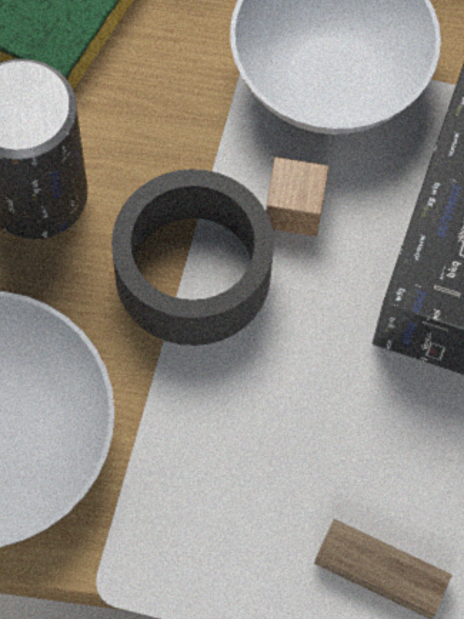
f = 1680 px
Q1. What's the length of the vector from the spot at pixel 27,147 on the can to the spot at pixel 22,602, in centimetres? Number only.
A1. 87.8

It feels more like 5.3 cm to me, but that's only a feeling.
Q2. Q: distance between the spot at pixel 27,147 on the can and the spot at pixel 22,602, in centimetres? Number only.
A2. 87.8

